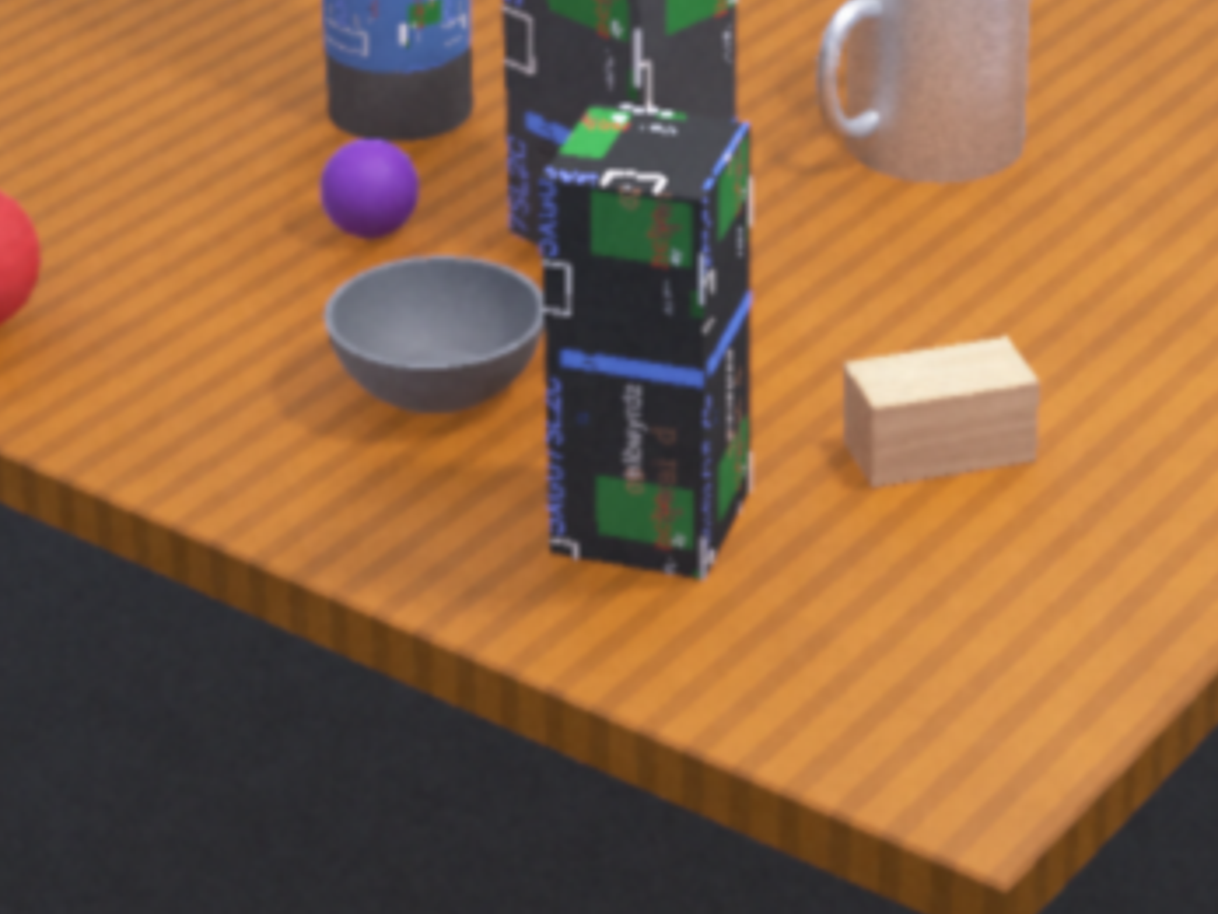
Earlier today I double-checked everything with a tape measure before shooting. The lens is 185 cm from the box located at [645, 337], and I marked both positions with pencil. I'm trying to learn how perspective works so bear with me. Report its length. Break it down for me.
Distance from the camera ~ 185.0 cm, as given
Edges: (644, 110), (644, 569)
Size in pixels = 569 - 110 = 459 px
Focal length ~ 3550 px
Real size = distance from the camera * size in pixels / focal length = 185.0 * 459 / 3550 = 23.9 cm
